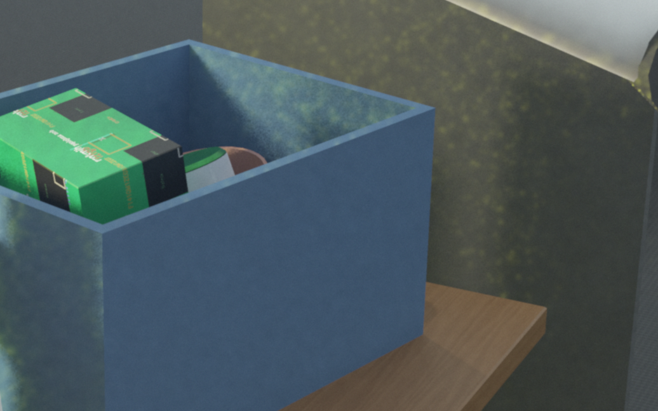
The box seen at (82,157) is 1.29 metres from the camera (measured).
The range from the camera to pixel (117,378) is 1.2 metres.
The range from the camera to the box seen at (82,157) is 1.29 metres.
